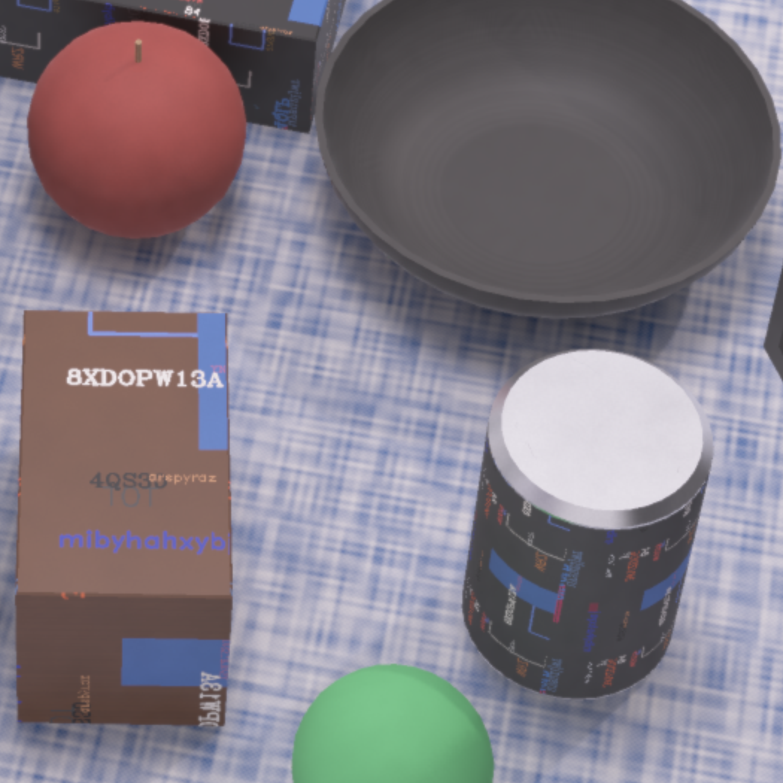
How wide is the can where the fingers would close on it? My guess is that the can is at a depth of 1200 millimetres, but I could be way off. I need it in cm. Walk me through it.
Distance from the camera ≈ 116.0 cm
Endpoints: (476, 499), (691, 549)
Apparent size = √((691 − 476)² + (549 − 499)²) = 221 px
Focal length ≈ 3480 px
True size = distance from the camera × apparent size ÷ focal length = 116.0 × 221 ÷ 3480 = 7.4 cm
